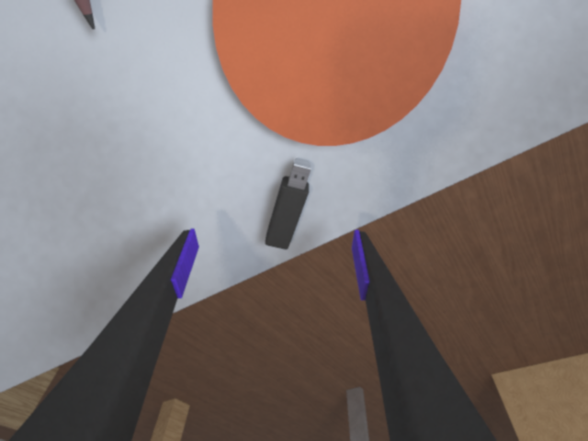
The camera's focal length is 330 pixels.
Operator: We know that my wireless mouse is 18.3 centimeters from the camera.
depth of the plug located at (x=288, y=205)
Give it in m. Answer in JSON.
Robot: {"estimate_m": 0.158}
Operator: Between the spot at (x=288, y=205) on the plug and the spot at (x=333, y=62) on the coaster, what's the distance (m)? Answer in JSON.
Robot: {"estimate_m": 0.065}
